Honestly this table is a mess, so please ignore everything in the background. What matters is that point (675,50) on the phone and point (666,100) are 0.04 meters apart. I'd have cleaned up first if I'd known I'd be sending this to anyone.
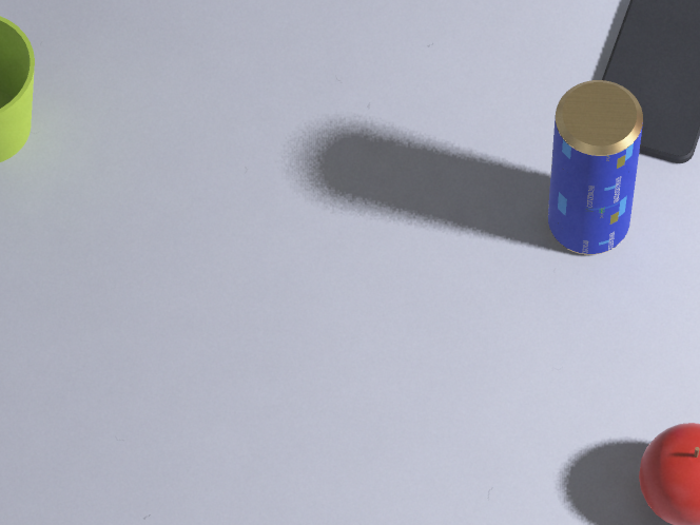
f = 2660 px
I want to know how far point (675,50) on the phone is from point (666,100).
0.04 meters
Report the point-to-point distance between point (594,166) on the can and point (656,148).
0.14 meters
